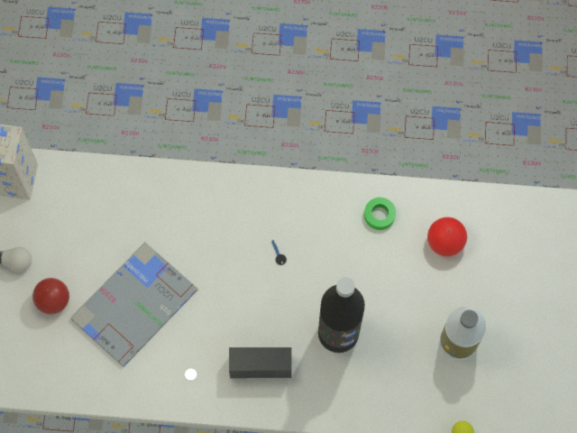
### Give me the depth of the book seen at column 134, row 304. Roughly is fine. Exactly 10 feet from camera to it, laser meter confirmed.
10 feet

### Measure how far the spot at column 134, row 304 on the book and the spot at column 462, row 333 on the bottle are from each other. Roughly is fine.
2 feet

